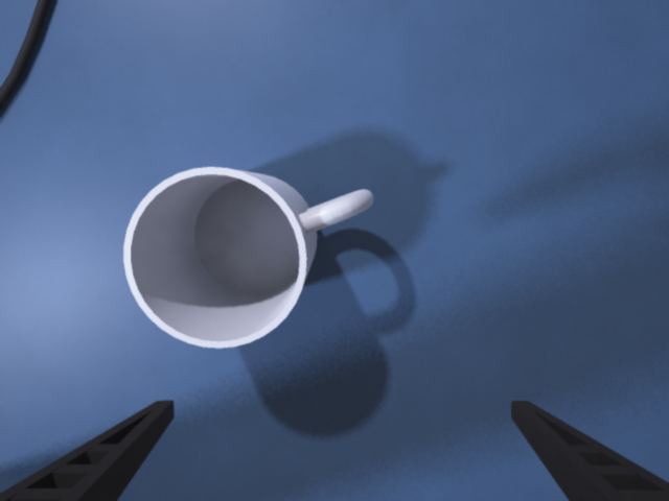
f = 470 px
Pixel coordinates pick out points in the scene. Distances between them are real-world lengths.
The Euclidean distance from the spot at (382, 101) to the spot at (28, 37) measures 8.4 in.
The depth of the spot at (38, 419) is 12.5 in.
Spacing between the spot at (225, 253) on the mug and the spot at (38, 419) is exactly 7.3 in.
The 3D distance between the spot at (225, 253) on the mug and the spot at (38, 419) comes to 7.3 in.
